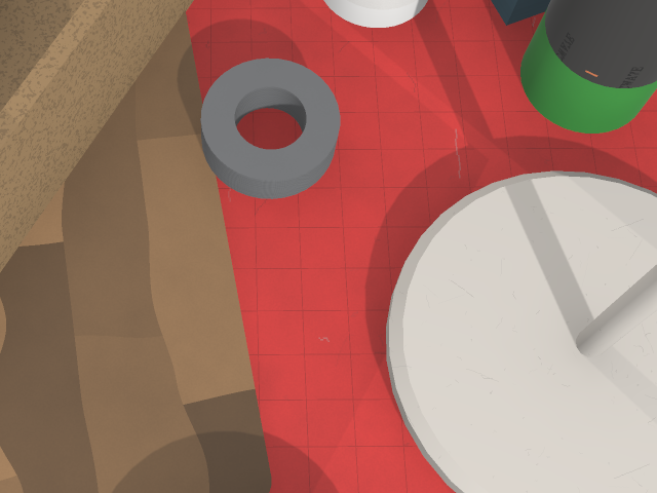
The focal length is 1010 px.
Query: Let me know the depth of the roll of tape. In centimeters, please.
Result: 46
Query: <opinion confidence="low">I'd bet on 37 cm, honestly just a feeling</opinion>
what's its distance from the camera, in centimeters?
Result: 46
